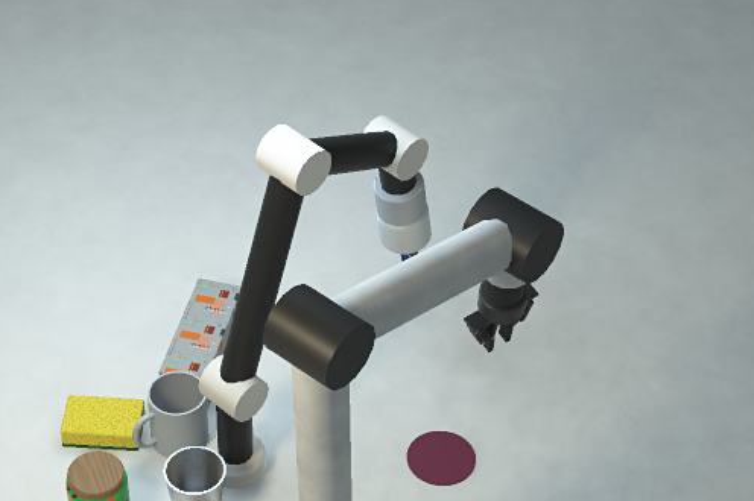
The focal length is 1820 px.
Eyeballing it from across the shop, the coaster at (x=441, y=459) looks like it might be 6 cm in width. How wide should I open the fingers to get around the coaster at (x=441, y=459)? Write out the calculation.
Depth ≈ 265.6 cm
Endpoints: (406, 458), (475, 458)
Size in the image = 475 − 406 = 69 px
Real size = depth × size in the image ÷ focal length = 265.6 × 69 ÷ 1820 = 10.1 cm
